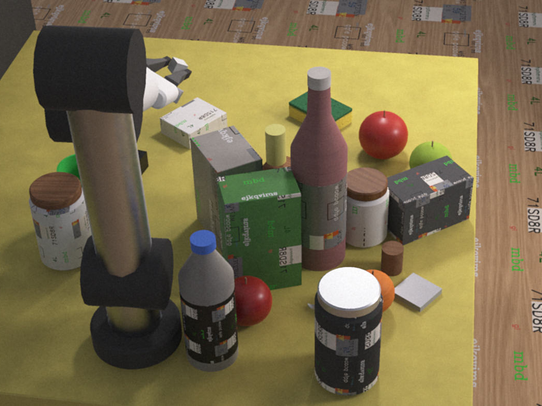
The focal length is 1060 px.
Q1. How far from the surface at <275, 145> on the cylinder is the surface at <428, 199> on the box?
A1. roughly 23 cm

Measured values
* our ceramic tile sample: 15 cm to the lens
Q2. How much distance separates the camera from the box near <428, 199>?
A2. Looks like 150 cm.

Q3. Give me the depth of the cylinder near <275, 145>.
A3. I'd estimate 150 cm.

